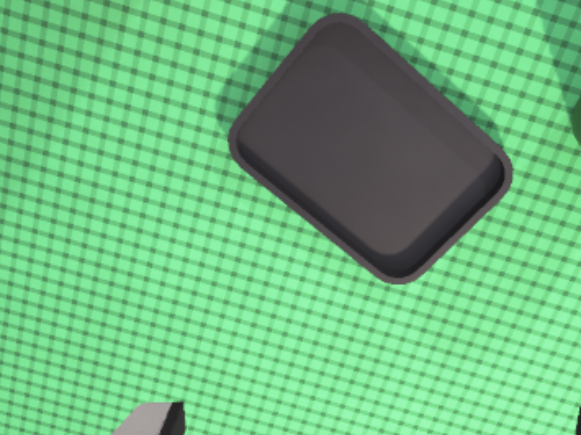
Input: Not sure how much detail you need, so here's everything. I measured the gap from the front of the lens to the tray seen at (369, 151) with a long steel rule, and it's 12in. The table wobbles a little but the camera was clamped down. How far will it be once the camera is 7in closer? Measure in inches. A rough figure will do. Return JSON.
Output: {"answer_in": 5}
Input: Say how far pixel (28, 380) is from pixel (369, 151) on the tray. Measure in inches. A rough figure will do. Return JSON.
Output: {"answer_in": 10}
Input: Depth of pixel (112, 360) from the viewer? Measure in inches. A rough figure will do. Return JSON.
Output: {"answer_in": 15}
